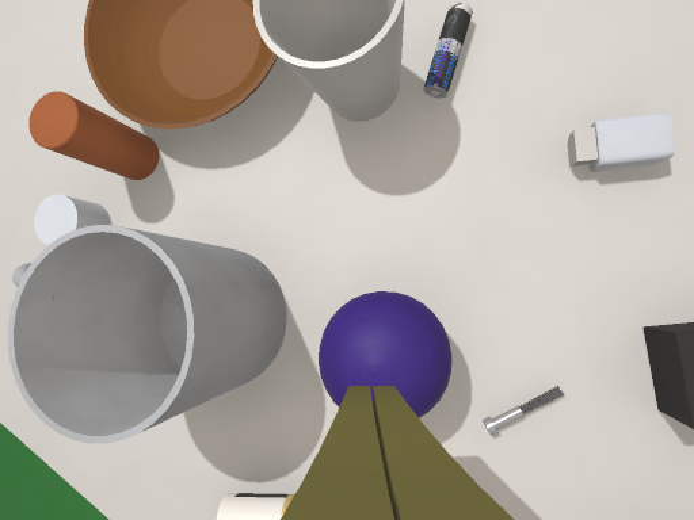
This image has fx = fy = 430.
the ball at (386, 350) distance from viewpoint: 188 mm
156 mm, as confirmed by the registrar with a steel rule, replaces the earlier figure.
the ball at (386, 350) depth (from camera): 156 mm
